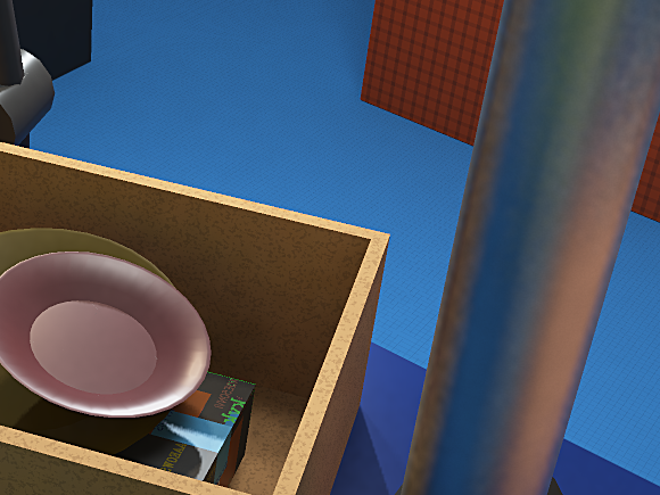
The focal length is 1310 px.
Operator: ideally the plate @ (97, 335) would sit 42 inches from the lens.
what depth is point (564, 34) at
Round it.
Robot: Somewhere near 20 inches.
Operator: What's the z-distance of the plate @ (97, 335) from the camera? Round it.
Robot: 36 inches from the camera.
